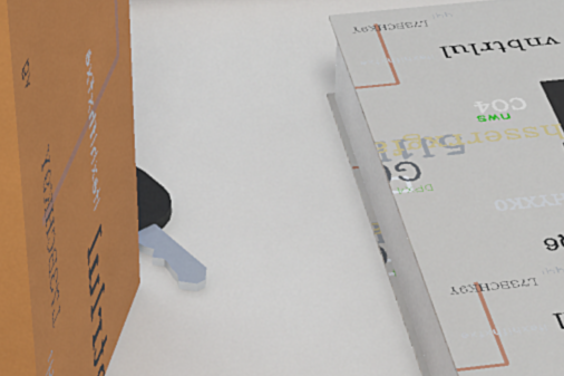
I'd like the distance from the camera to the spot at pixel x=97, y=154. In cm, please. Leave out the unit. 41.2
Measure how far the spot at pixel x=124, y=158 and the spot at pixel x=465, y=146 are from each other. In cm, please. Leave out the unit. 7.7
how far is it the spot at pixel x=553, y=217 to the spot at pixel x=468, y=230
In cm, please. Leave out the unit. 1.8
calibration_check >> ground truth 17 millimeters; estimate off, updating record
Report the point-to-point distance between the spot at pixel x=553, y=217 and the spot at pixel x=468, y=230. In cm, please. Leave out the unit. 1.7
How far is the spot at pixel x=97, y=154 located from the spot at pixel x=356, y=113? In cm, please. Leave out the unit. 9.2
